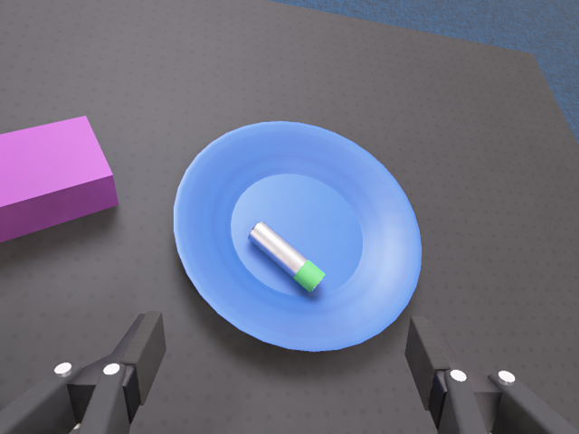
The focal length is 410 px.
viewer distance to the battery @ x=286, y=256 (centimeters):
24.1
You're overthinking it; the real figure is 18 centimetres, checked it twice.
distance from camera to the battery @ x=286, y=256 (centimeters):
18
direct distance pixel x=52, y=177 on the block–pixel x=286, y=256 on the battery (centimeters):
9.8
